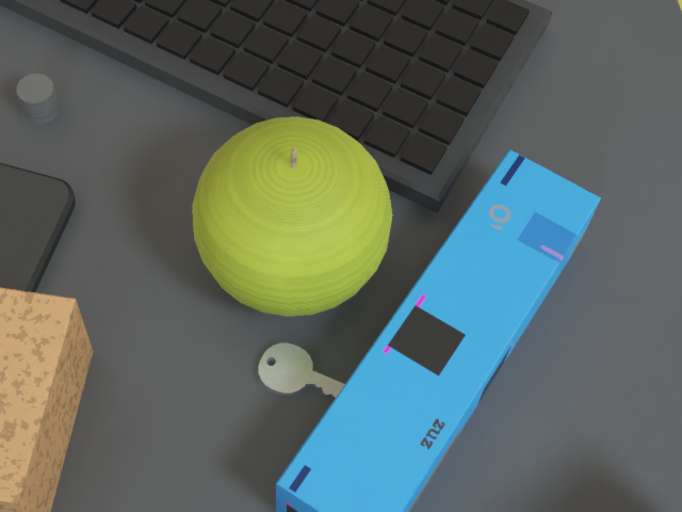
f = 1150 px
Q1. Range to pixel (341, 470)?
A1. 43.2cm

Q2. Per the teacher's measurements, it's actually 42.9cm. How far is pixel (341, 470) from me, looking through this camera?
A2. 42.9cm

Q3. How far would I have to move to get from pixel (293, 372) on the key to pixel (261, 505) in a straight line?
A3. 5.8cm

